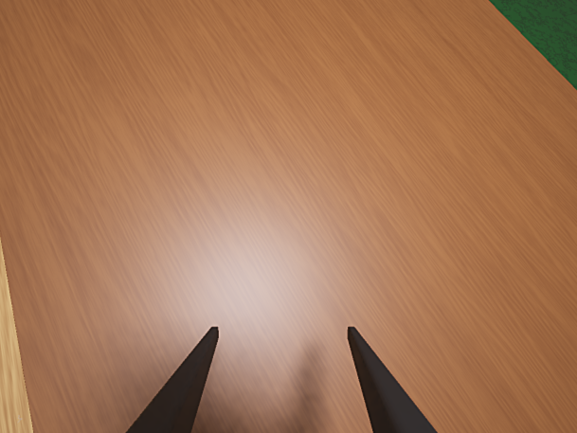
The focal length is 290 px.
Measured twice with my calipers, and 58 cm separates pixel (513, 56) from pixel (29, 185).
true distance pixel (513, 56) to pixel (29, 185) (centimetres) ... 58
